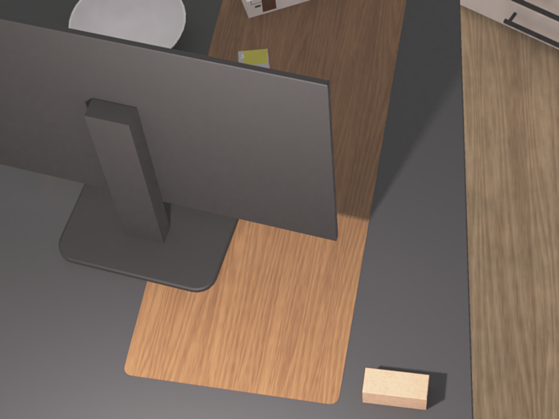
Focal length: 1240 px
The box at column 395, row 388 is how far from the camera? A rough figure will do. 1.5 metres
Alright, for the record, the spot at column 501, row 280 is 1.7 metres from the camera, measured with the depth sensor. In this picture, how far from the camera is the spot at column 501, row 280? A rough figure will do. 1.7 metres
